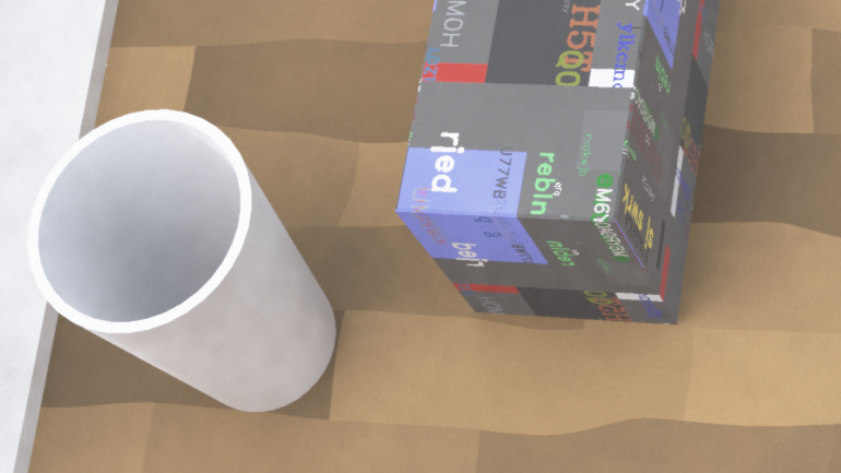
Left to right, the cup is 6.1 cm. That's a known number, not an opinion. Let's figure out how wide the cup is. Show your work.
True span ≈ 6.1 cm (your figure)
There's nothing to calculate: the width is 6.1 cm.
